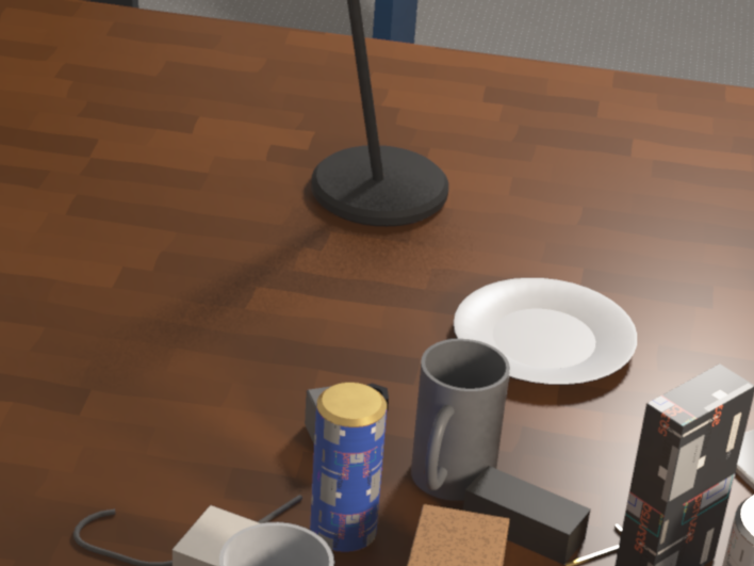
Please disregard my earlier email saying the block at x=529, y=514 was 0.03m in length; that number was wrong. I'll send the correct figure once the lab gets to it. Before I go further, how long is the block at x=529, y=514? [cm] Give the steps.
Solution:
Depth: about 146.7 cm
Opposite edges: (465, 489), (584, 540)
Size in the image = sqrt((584 - 465)^2 + (540 - 489)^2) = 129 px
Focal length: about 1840 px
Physical size = depth * size in the image / focal length = 146.7 * 129 / 1840 = 10.3 cm
